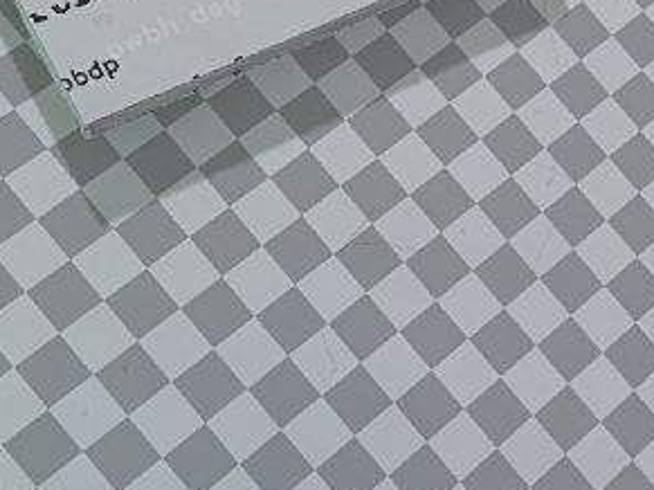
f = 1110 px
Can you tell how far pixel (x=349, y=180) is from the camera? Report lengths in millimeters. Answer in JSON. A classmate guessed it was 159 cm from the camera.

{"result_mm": 327}

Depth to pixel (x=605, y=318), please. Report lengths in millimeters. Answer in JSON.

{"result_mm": 326}

